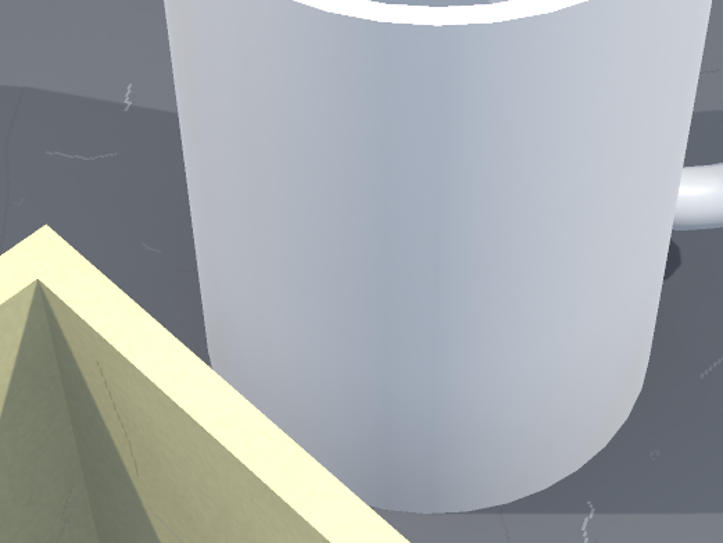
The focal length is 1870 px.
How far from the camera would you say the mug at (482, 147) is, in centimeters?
23 centimetres
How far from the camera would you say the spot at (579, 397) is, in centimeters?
28 centimetres
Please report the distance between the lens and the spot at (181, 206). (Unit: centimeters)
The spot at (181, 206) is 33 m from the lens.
I think there's been a mix-up: it looks like 33 centimetres, not 33 m.
